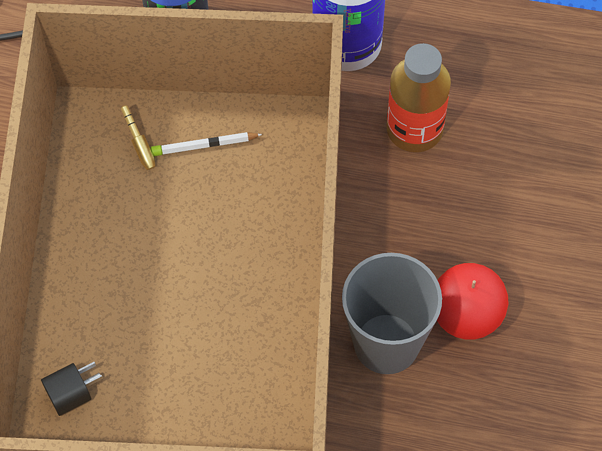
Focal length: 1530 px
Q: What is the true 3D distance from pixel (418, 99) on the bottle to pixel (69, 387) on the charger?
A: 37 cm
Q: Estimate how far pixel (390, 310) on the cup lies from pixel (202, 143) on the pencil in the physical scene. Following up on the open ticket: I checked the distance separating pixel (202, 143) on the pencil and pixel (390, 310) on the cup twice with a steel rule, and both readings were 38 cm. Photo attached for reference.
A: 38 cm
